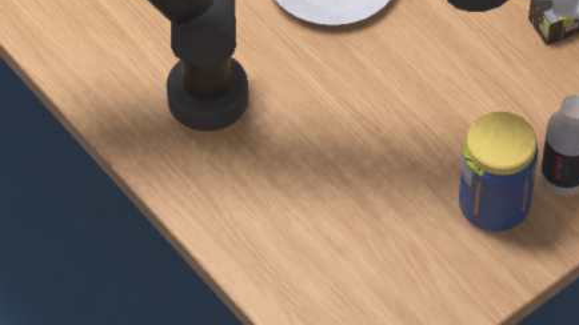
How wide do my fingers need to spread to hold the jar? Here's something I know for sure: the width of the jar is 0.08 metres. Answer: 0.08 metres
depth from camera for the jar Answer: 2.55 metres
